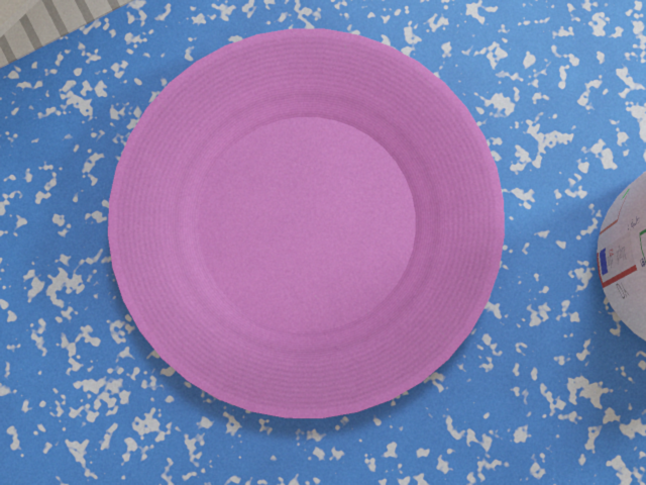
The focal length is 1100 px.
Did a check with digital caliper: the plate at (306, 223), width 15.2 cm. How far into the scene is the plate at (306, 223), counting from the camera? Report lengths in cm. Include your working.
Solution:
True span ≈ 15.2 cm, as given
Edge pixels: (108, 223), (504, 223)
Apparent span = 504 − 108 = 396 px
Depth = focal length × true span / apparent span = 1100 × 15.2 / 396 = 42.2 cm
